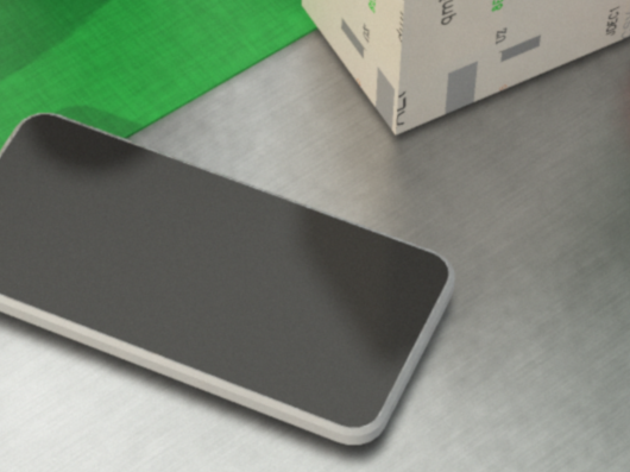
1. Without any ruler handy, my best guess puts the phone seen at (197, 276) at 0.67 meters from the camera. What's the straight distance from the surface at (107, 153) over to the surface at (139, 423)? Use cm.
They're about 9.8 centimeters apart.
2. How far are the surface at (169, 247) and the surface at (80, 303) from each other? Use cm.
Just about 3.4 centimeters.
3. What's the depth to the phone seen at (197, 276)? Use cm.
I'd estimate 77.4 centimeters.
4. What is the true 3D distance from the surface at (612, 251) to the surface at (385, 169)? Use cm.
My estimate is 7.9 centimeters.
